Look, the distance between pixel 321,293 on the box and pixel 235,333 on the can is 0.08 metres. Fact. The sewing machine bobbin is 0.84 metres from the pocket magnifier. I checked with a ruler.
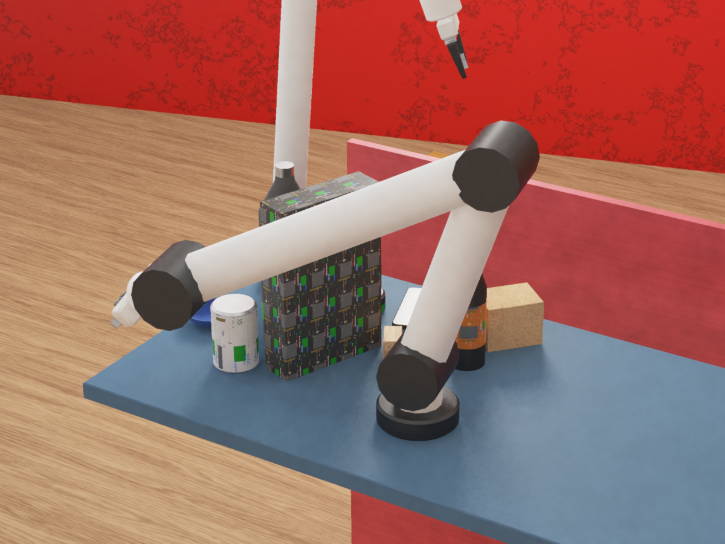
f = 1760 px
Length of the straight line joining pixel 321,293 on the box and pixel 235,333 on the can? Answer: 0.08 metres.
